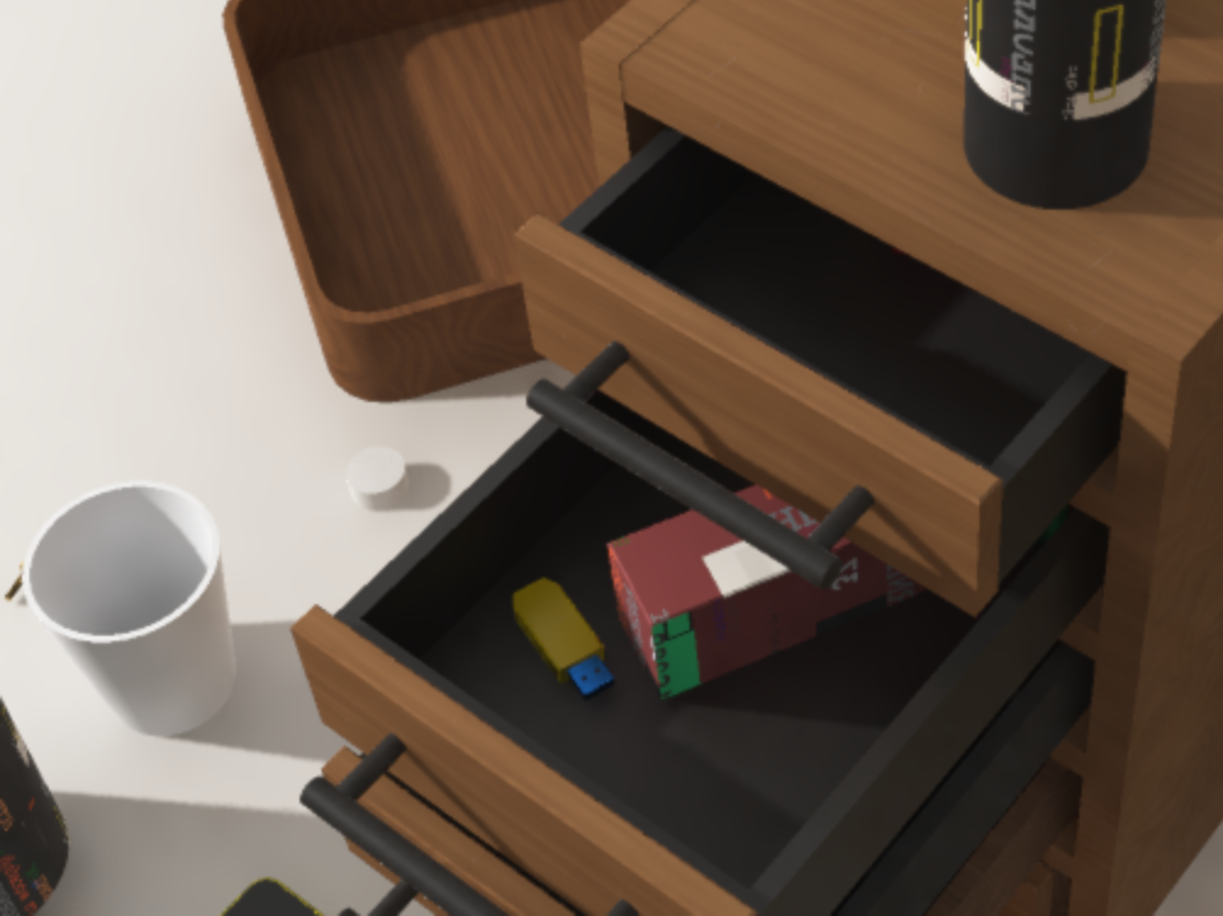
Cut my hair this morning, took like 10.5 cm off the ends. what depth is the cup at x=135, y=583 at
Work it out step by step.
True size: about 11.7 cm
Edge pixels: (73, 502), (227, 697)
Size in pixels = sqrt((227 - 73)^2 + (697 - 502)^2) = 248 px
Focal length: about 2450 px
Distance = focal length * true size / size in pixels = 2450 * 11.7 / 248 = 115.6 cm
